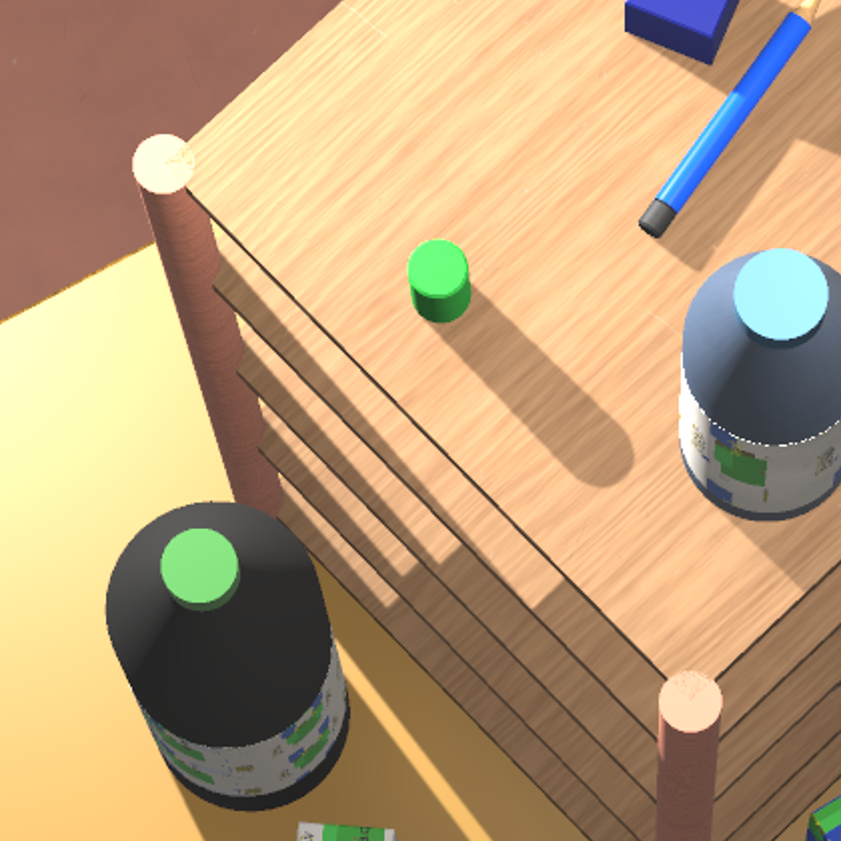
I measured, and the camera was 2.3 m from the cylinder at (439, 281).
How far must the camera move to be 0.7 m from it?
1.6 m
